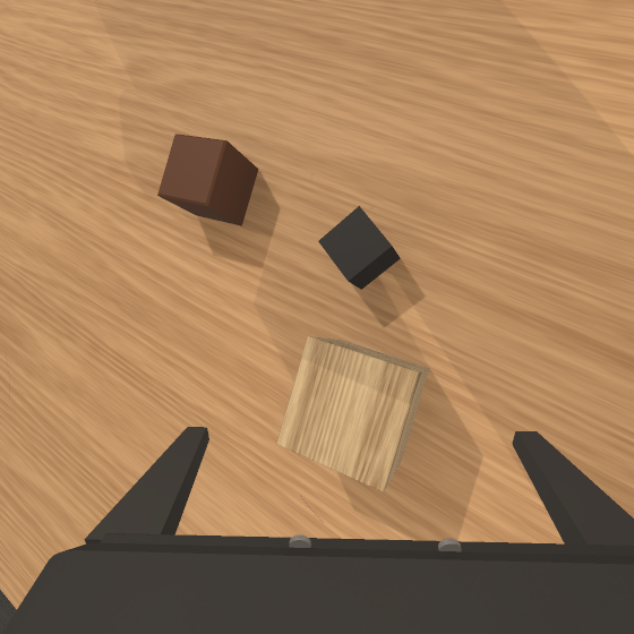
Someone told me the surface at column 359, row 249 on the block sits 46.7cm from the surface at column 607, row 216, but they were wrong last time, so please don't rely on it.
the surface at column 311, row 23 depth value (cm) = 23.1
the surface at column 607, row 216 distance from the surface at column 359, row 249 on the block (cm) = 10.9
